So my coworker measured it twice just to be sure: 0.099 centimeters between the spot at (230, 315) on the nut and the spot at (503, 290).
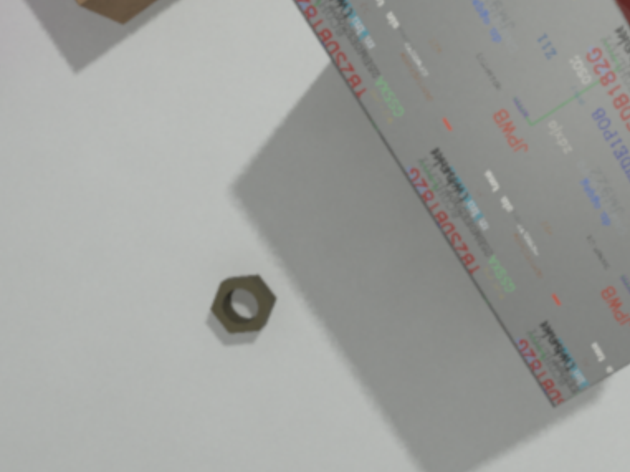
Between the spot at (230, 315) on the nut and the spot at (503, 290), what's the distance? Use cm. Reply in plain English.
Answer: It looks closer to 11.9 centimeters, so I'd double-check that 0.099 centimeters.
